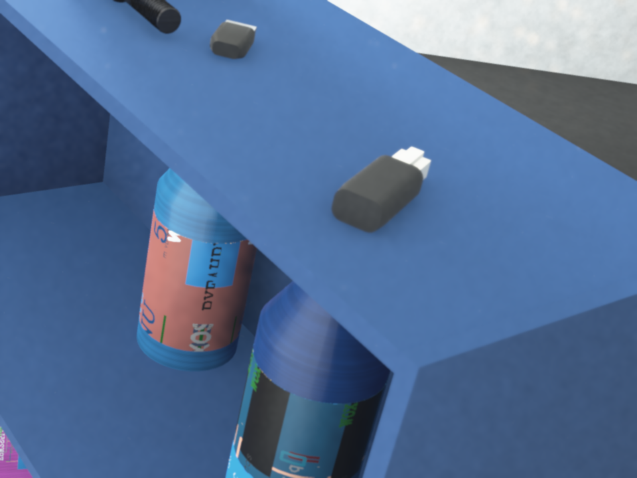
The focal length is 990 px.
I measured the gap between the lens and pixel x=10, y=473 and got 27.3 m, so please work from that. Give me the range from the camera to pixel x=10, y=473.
27.3 m can't be right. It looks like about 27.3 inches.
